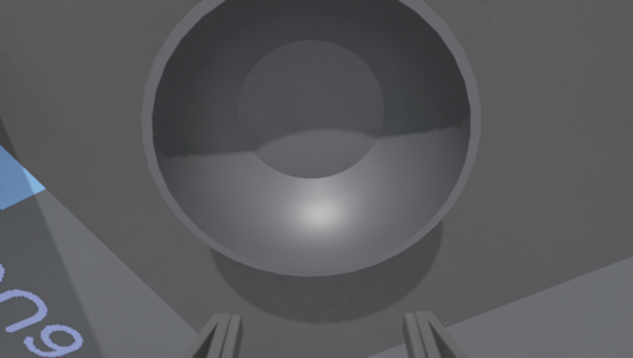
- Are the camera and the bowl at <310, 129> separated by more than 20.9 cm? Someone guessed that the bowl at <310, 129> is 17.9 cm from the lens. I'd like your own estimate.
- No.
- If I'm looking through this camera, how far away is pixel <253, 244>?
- 15.3 cm.
